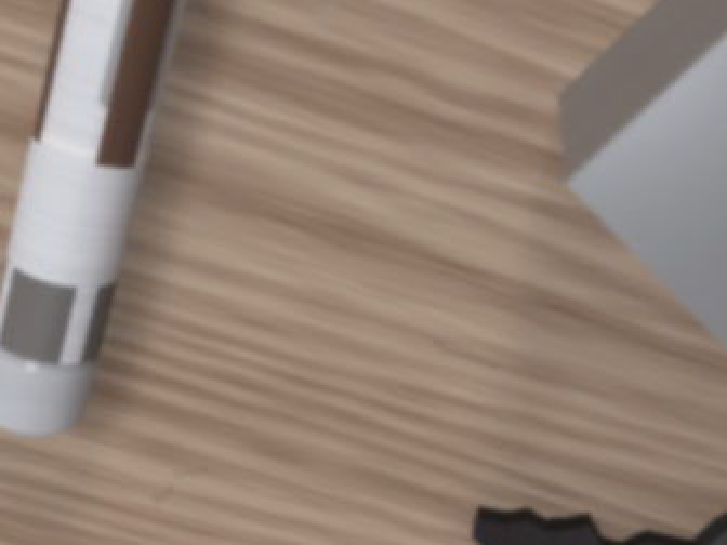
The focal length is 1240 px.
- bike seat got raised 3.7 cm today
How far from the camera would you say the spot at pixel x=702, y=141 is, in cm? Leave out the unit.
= 8.4
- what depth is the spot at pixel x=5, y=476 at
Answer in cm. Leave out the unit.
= 13.8
